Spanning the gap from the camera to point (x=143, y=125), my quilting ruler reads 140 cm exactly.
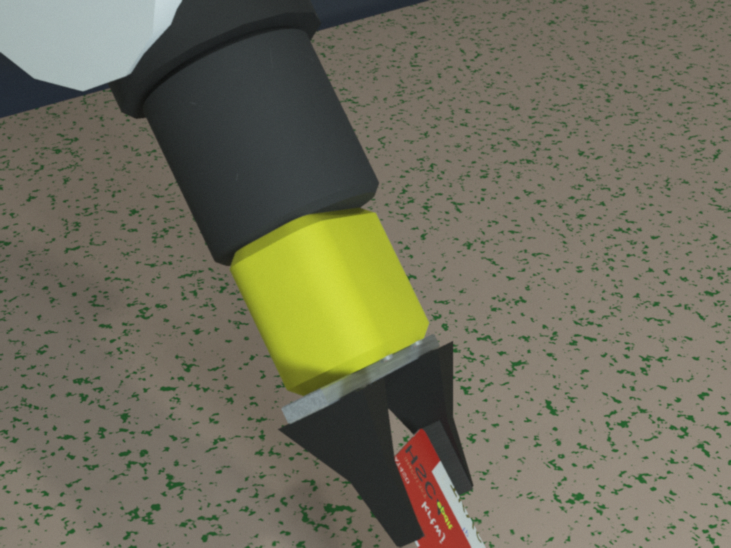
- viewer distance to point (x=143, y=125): 140 cm
